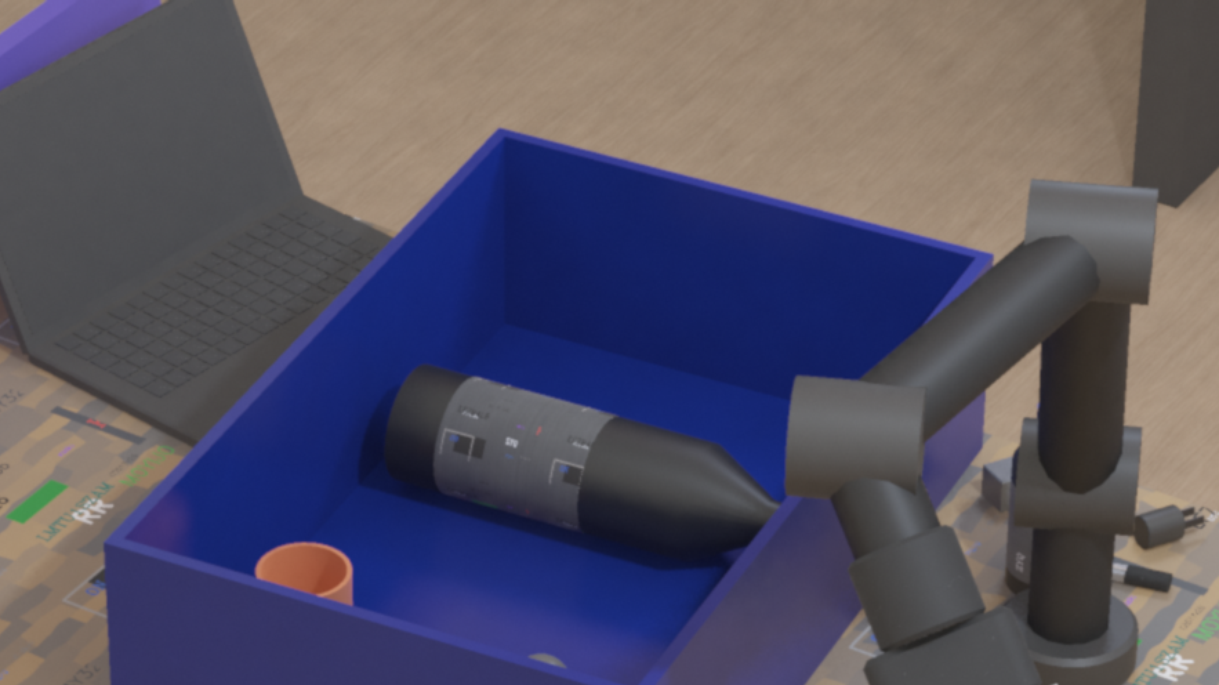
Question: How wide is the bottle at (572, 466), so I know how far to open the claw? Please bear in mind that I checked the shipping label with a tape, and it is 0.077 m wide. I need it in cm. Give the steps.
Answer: Distance ≈ 408.5 cm
Edge pixels: (566, 528), (599, 412)
Apparent size = √((599 − 566)² + (528 − 412)²) = 121 px
Focal length ≈ 5690 px
Actual size = distance × apparent size ÷ focal length = 408.5 × 121 ÷ 5690 = 8.7 cm
